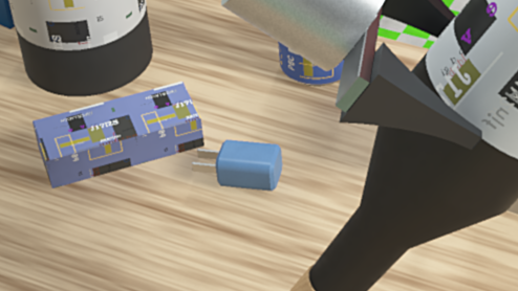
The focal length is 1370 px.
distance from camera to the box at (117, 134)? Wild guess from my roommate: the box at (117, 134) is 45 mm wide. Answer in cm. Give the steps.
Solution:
Actual span ≈ 4.5 cm
Edges: (110, 101), (129, 166)
Span in the image = √((129 − 110)² + (166 − 101)²) = 68 px
Depth = focal length × actual span ÷ span in the image = 1370 × 4.5 ÷ 68 = 90.7 cm
